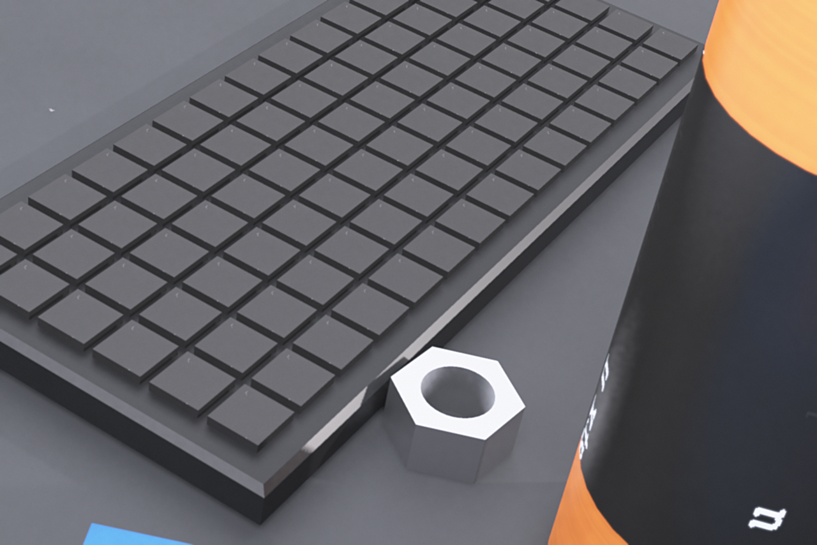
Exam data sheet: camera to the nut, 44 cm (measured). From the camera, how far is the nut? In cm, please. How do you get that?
Depth = 44.0 cm (from the question)
No estimate is needed, so the answer is 44.0 cm.
